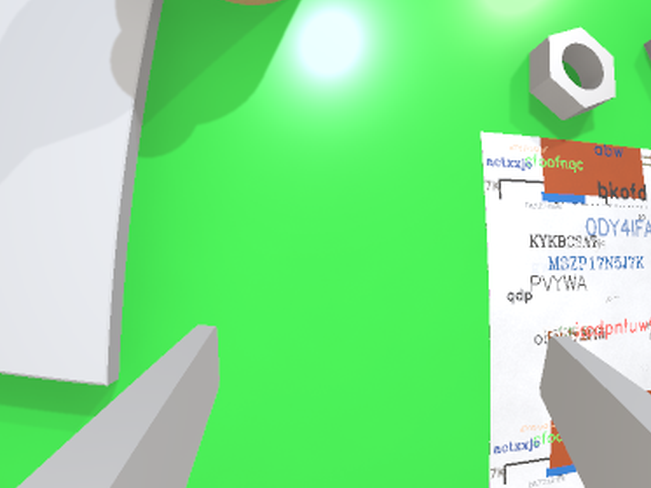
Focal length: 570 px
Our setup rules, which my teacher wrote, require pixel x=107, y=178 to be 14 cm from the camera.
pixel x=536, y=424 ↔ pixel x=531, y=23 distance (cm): 16.6
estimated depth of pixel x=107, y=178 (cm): 16.6
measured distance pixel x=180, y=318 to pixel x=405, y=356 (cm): 7.8
